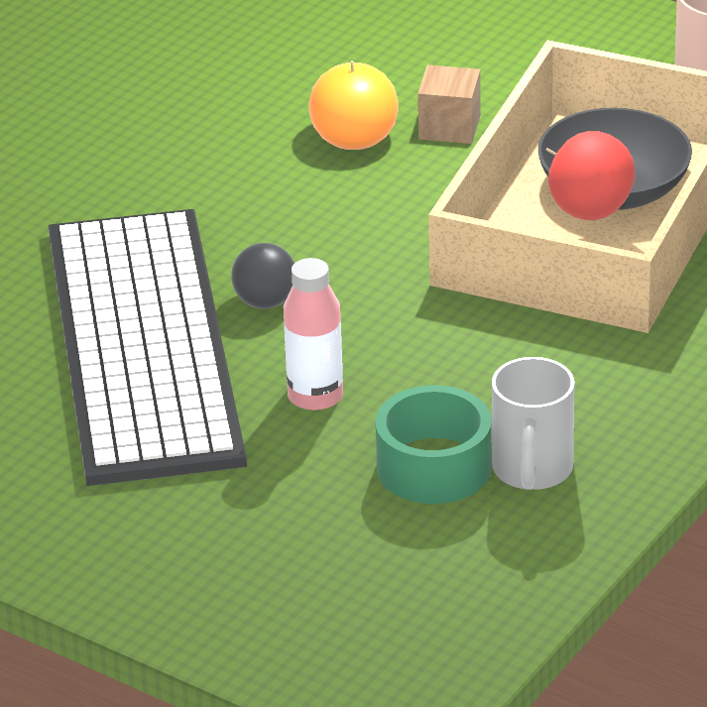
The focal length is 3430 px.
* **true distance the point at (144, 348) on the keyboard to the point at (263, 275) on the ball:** 0.4 ft
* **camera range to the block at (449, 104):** 10.3 ft
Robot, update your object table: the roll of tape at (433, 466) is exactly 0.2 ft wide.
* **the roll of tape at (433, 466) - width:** 0.2 ft
